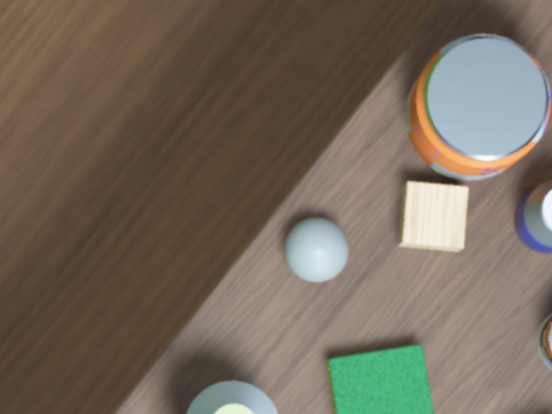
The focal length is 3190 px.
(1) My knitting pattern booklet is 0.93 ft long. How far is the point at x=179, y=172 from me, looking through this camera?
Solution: 9.2 ft
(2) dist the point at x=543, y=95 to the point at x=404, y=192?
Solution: 0.4 ft
